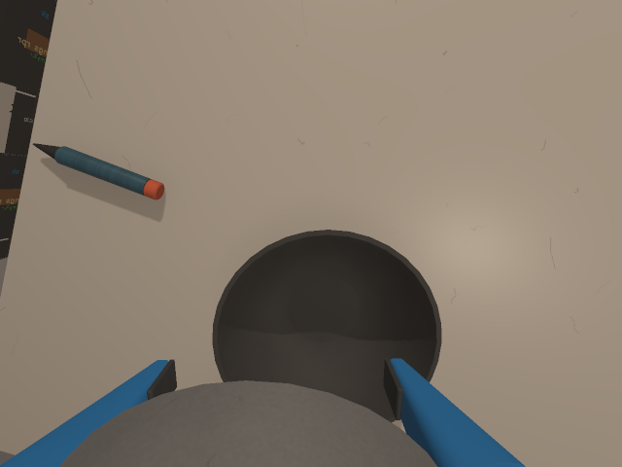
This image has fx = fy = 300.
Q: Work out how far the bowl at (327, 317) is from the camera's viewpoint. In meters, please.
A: The depth is 0.228 m.
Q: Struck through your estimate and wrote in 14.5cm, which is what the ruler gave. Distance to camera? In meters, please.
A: That's 0.145 m.
